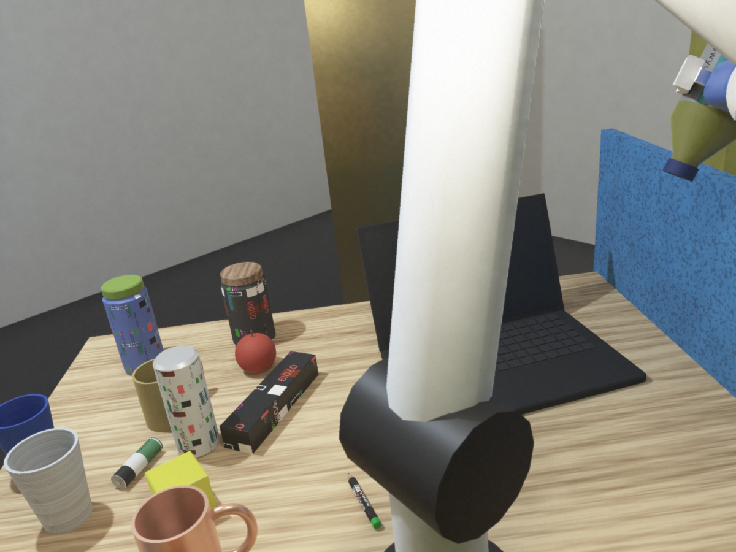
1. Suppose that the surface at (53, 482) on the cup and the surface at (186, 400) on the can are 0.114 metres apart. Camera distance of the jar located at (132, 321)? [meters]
0.661 metres.
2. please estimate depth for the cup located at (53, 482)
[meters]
0.458 metres.
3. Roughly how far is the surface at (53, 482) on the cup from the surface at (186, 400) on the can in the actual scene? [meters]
0.114 metres.
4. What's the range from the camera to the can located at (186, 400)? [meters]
0.522 metres.
